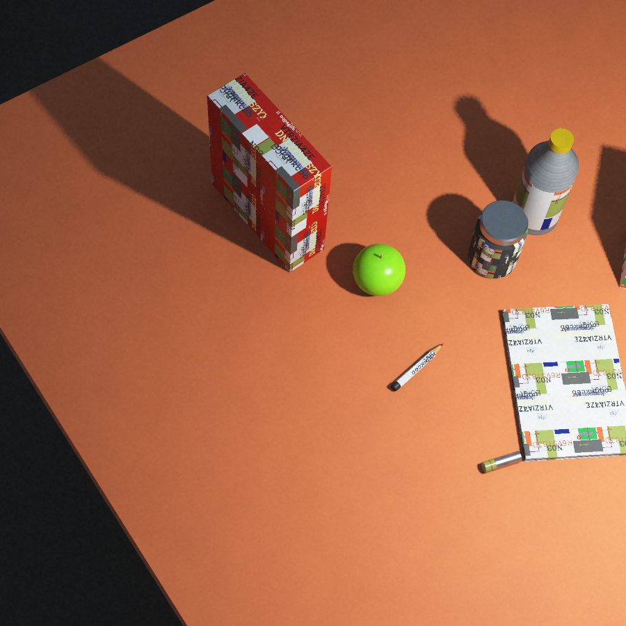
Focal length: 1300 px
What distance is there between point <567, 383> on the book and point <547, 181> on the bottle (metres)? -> The distance is about 0.26 m.
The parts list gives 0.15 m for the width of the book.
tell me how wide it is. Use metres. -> No need to estimate: it's 0.15 m.
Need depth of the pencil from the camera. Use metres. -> The camera is 1.73 m from the pencil.
